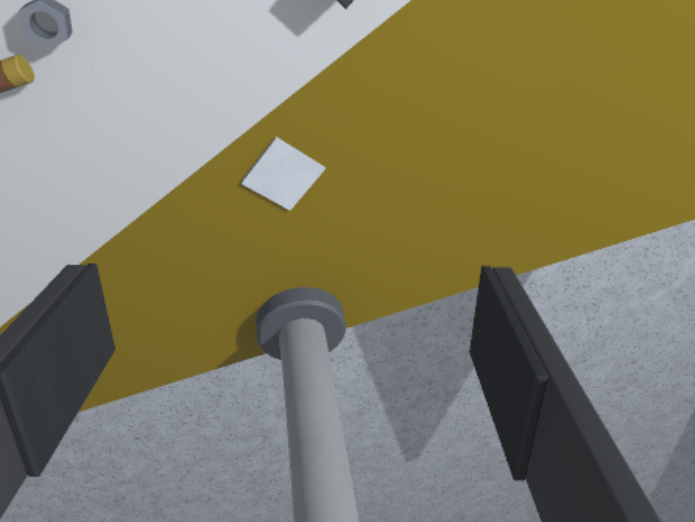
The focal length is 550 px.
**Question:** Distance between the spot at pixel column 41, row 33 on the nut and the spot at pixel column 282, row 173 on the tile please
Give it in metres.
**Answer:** 0.19 m

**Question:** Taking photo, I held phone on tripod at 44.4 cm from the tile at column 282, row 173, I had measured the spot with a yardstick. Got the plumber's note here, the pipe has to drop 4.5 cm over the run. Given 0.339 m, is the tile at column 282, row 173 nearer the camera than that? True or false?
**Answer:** False

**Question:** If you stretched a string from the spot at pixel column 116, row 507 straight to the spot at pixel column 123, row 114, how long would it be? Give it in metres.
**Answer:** 2.225 m

